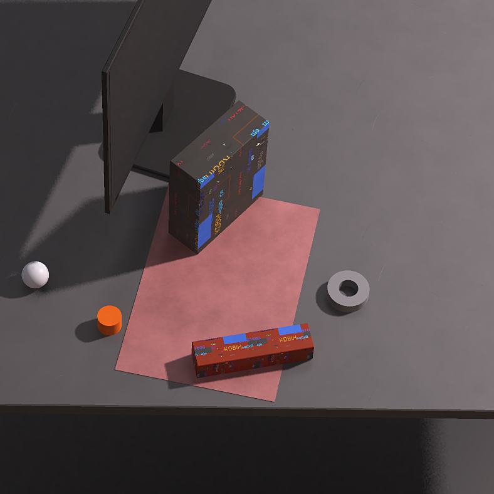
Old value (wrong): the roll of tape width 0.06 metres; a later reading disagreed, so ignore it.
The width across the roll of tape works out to 0.07 metres.
